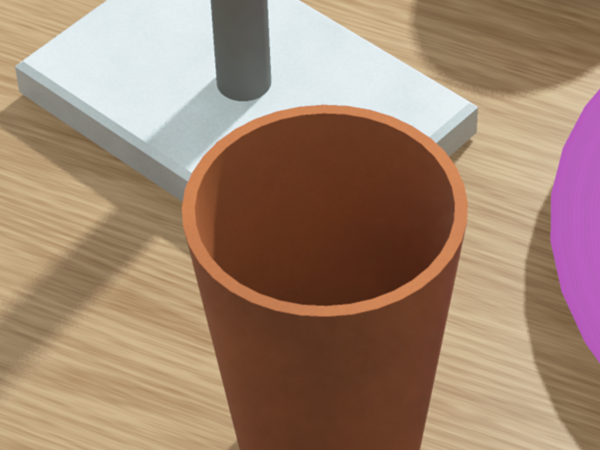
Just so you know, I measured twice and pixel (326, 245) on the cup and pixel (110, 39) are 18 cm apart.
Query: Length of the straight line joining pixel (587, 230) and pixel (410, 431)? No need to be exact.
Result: It comes to 13 cm.
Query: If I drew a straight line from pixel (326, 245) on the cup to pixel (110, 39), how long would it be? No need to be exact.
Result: I'll go with the given 18 cm.
